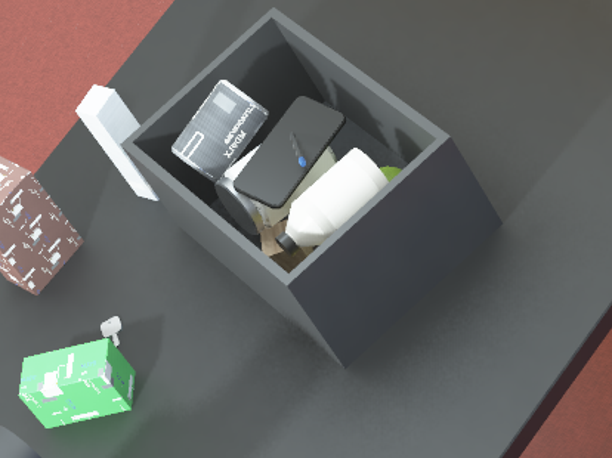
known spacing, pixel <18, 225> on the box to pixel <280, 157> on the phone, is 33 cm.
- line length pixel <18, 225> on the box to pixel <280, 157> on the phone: 33 cm.
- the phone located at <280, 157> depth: 320 cm.
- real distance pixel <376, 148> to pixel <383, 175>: 18 cm.
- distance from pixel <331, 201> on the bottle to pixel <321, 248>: 9 cm.
